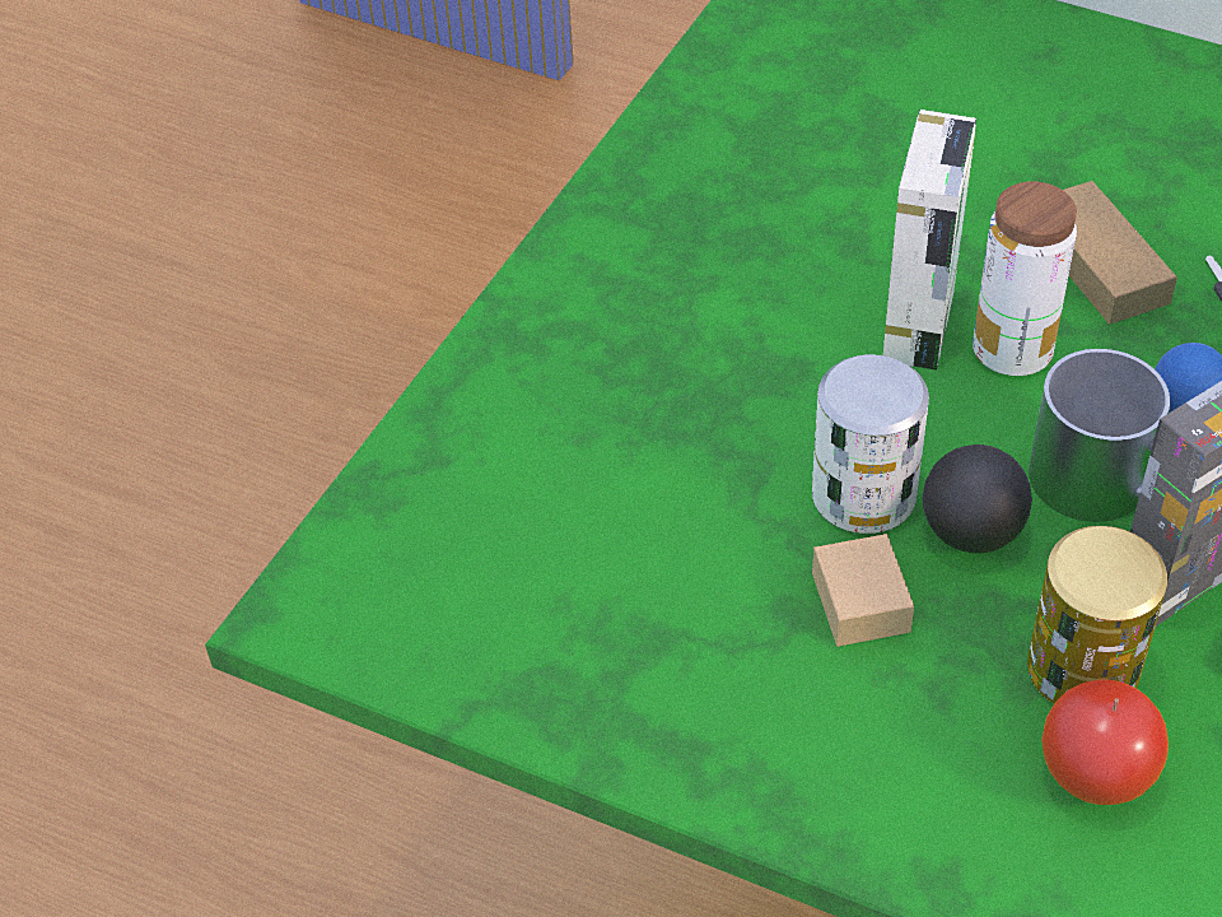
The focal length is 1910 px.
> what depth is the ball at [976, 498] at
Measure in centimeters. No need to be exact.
127 centimeters.
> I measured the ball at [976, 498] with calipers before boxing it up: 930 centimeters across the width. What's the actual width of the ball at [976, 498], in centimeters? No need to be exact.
That 930 centimeters doesn't fit this picture. I'd estimate 7 centimeters.
